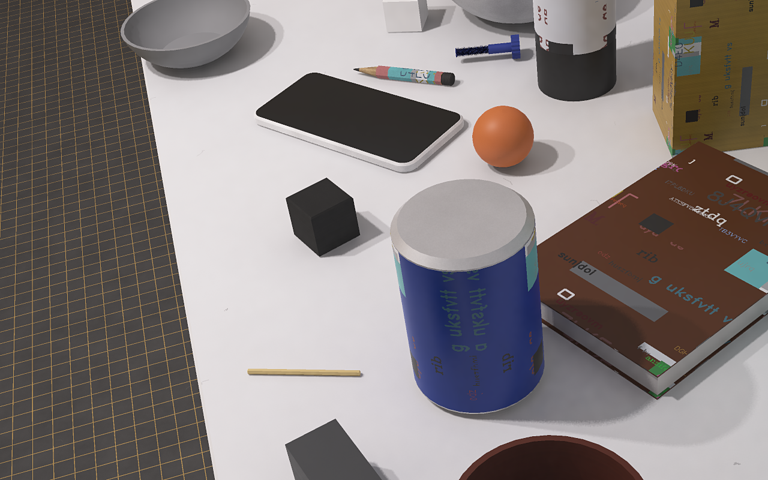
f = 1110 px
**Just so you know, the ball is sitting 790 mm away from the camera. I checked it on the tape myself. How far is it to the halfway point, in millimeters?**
395 mm

